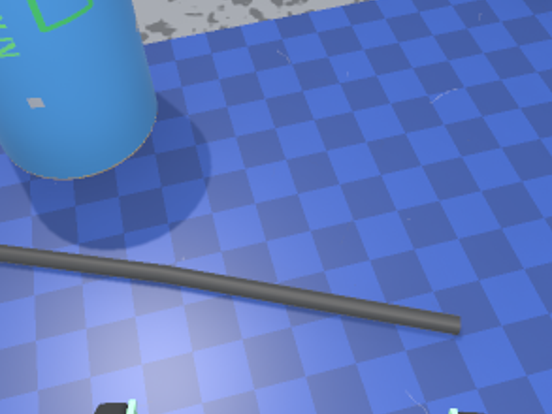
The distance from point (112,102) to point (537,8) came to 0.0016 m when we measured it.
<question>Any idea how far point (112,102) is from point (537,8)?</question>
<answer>That 0.0016 m doesn't fit this picture. I'd estimate 0.206 m.</answer>
